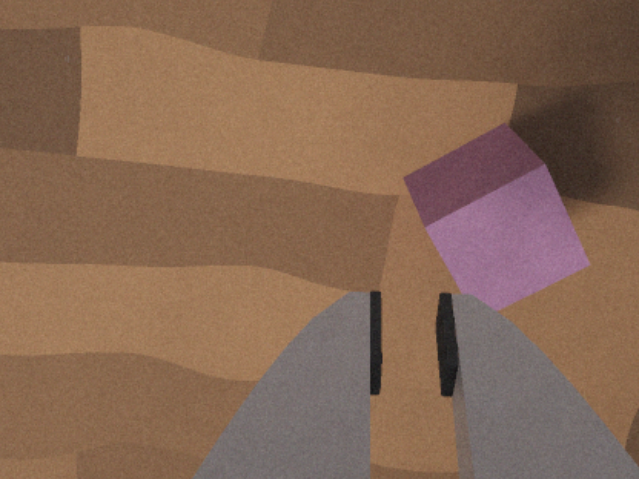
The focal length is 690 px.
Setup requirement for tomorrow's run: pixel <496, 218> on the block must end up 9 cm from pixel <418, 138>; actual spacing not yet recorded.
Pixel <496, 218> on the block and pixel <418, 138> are 5 cm apart.
